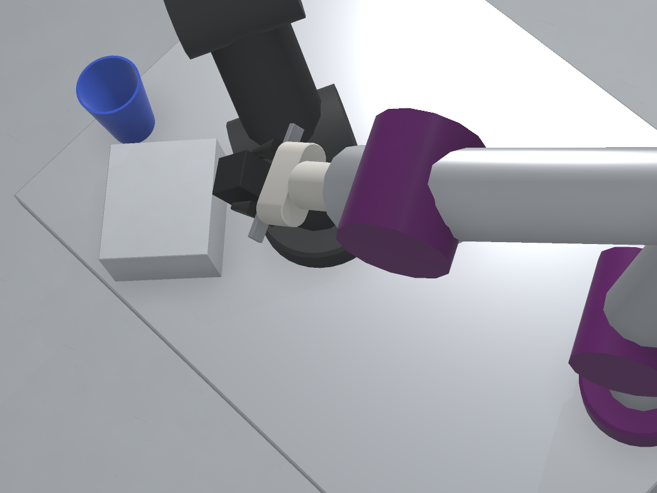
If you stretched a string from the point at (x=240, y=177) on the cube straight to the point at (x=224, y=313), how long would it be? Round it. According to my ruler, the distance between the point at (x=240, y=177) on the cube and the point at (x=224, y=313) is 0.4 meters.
0.4 meters.
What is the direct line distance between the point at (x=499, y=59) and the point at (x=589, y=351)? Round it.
0.6 meters.
